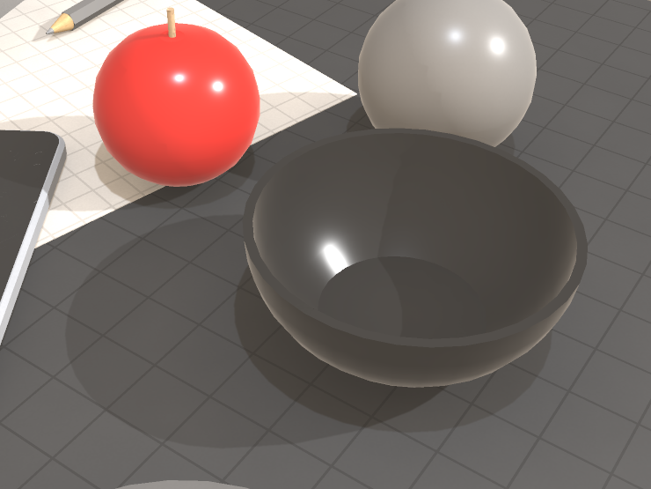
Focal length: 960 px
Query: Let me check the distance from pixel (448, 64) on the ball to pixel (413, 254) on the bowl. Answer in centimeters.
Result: 6.6cm
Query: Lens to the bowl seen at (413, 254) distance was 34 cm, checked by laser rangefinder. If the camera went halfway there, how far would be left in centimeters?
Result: 17cm
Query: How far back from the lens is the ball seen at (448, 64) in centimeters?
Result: 34.4cm
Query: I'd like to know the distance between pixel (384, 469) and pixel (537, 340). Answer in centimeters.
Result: 5.7cm
